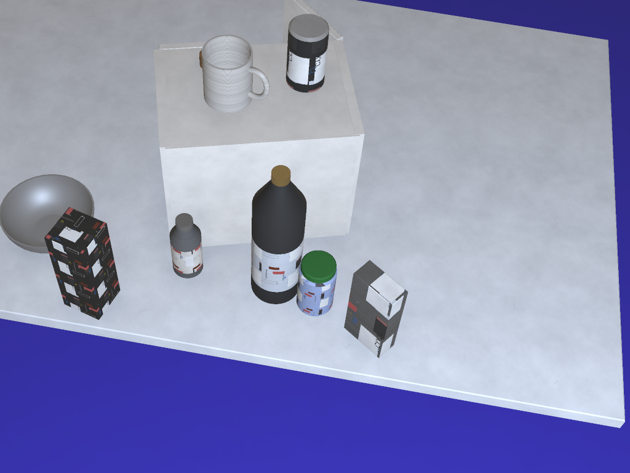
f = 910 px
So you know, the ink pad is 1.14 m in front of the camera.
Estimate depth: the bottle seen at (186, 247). Around 1.55 m.
